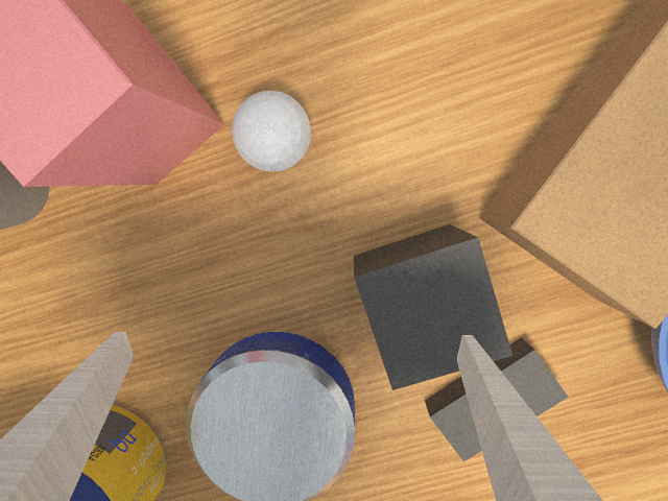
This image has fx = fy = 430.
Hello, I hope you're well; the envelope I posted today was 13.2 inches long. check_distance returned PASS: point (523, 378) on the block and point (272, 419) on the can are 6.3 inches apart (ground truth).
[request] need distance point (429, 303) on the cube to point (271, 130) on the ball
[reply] Around 4.9 inches.
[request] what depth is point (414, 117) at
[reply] Around 10.7 inches.
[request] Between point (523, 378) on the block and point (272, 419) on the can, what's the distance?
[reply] 6.3 inches.
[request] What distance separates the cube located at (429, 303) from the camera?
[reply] Around 8.8 inches.
